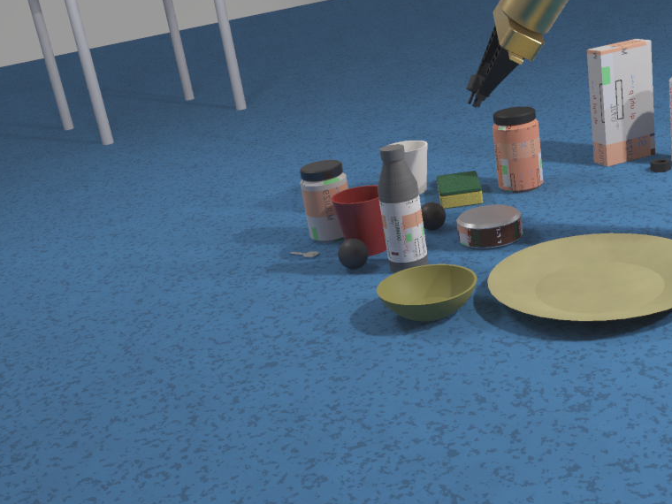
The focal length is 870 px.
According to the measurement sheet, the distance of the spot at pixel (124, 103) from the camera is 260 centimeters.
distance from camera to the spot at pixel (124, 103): 260 centimeters
